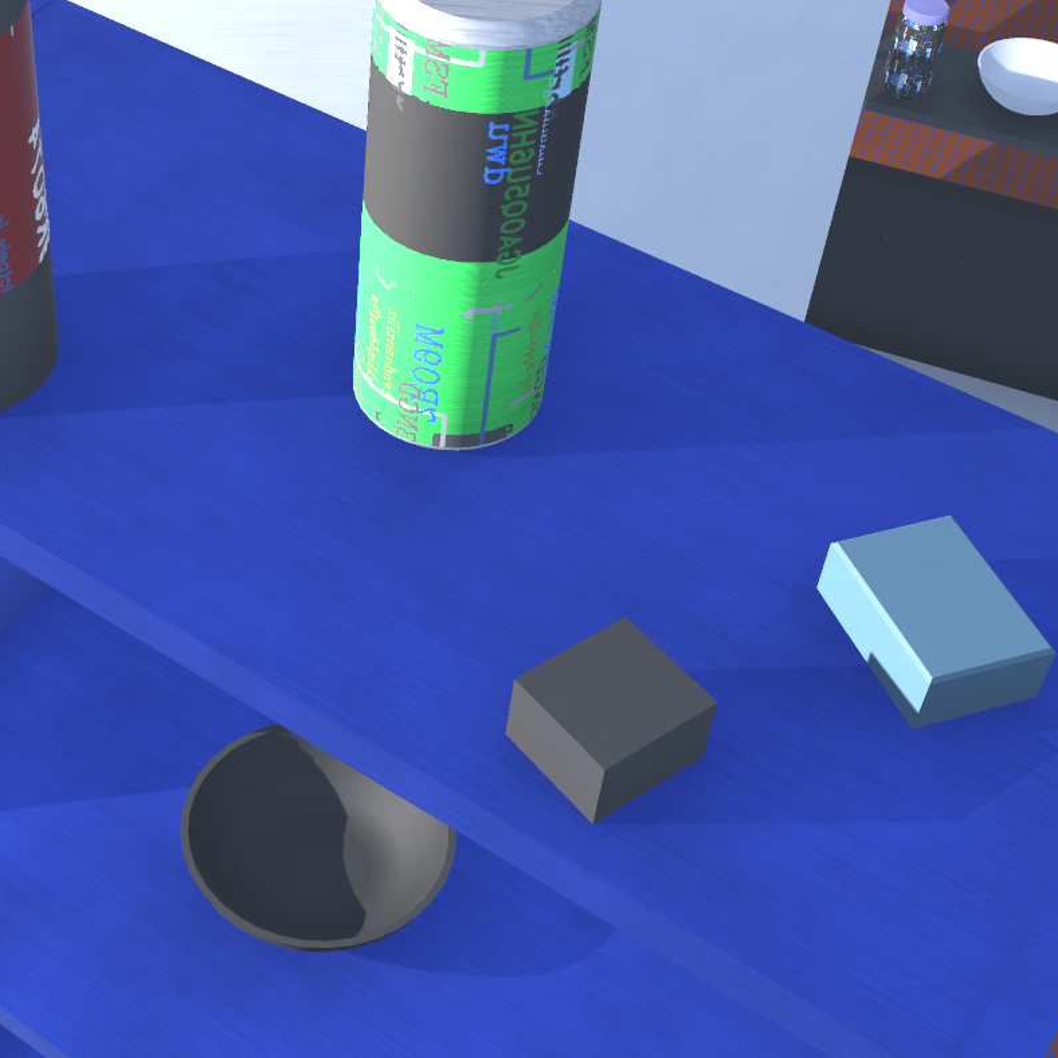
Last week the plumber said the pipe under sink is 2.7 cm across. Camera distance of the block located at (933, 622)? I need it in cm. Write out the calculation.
True size ≈ 3.8 cm
Endpoints: (868, 664), (997, 577)
Apparent size = sqrt((997 - 868)^2 + (664 - 577)^2) = 156 px
Focal length ≈ 1980 px
Distance from the camera = focal length * true size / apparent size = 1980 * 3.8 / 156 = 48.2 cm
